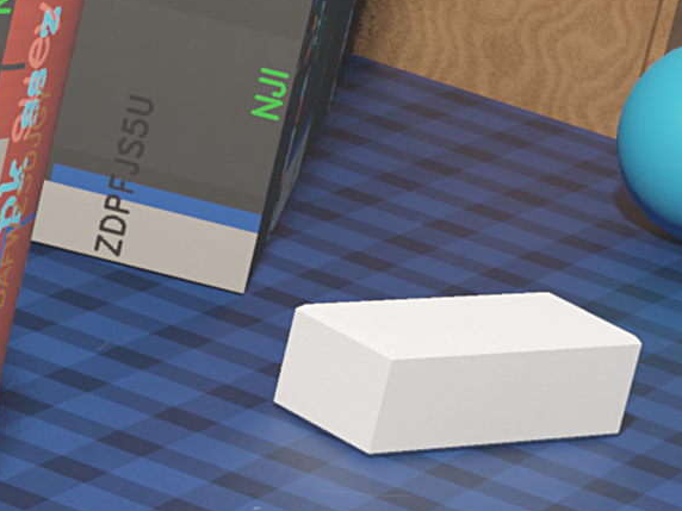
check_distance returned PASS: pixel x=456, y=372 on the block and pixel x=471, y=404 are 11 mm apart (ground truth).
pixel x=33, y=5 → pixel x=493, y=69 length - 518 mm.
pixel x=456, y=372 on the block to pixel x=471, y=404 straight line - 11 mm.
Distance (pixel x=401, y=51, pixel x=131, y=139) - 277 mm.
